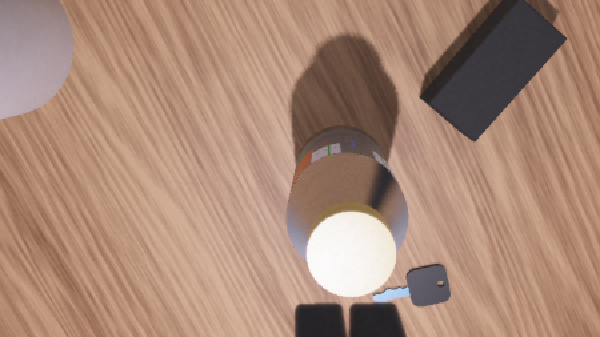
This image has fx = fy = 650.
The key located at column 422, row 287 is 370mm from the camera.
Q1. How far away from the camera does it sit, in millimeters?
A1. 370mm

